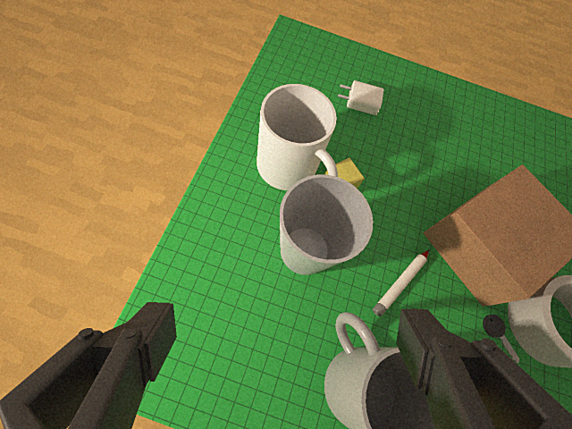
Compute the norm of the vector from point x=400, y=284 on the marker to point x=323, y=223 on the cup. Around 11.2 cm.
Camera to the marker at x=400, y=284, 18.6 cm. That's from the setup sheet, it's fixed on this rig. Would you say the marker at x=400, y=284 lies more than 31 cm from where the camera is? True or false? False.
